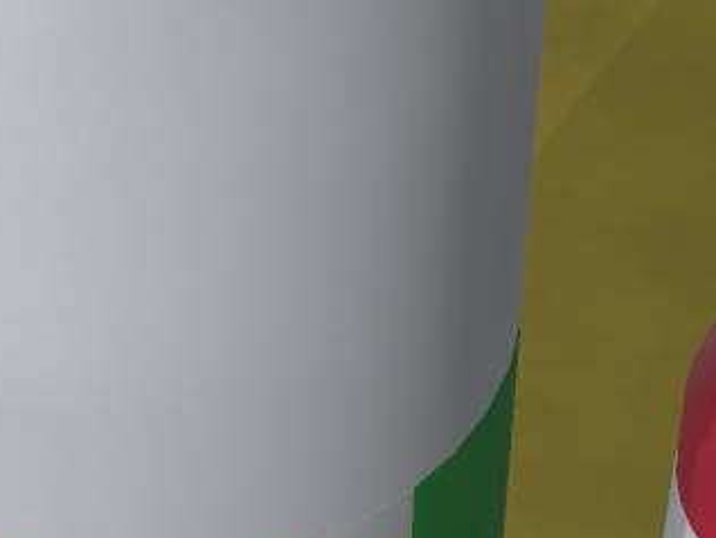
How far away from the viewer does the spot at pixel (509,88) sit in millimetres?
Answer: 310 mm
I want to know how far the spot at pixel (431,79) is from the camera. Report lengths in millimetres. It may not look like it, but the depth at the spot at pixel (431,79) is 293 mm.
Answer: 293 mm
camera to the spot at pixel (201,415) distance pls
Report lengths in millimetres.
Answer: 312 mm
